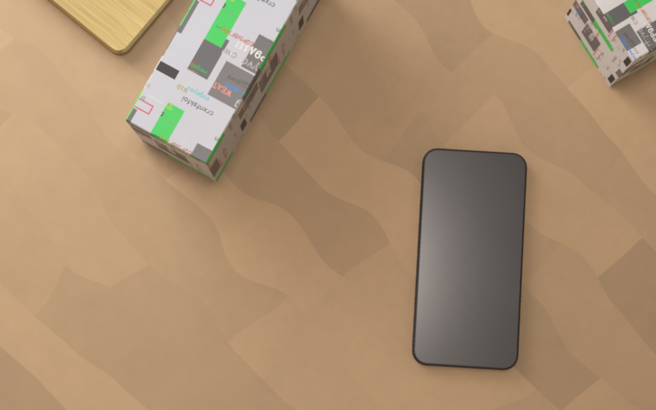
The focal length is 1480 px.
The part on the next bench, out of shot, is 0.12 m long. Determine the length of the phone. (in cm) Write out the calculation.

Distance from the camera ≈ 108.5 cm
Opposite edges: (464, 367), (476, 151)
Size in pixels = √((476 - 464)² + (367 - 151)²) = 216 px
Real size = distance from the camera · size in pixels / focal length = 108.5 · 216 / 1480 = 15.8 cm
